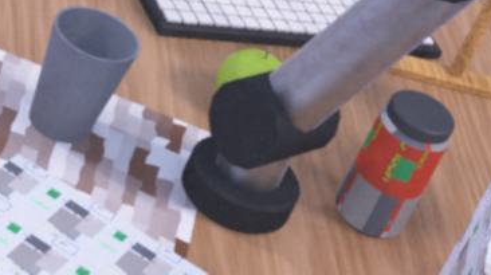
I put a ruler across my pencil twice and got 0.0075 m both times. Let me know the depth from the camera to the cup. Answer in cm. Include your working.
Physical span ≈ 12.4 cm
Opposite edges: (61, 141), (104, 12)
Span in pixels = sqrt((104 - 61)^2 + (141 - 12)^2) = 136 px
Focal length ≈ 2170 px
Depth = focal length * physical span / span in pixels = 2170 * 12.4 / 136 = 197.9 cm
